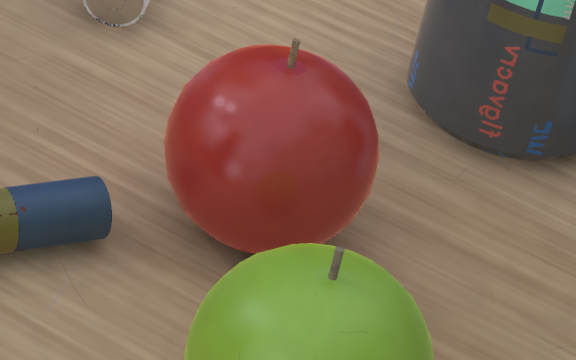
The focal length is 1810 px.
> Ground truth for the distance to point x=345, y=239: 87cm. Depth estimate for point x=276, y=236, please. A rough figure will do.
81cm.
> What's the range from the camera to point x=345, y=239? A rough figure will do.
87cm.
